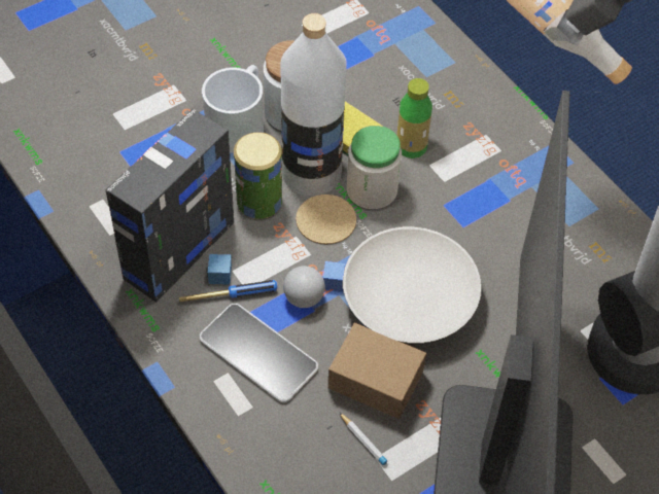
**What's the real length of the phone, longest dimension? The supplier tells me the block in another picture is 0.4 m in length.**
0.16 m.

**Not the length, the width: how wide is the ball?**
0.05 m.

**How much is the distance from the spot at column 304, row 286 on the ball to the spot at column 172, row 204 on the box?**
0.21 m.

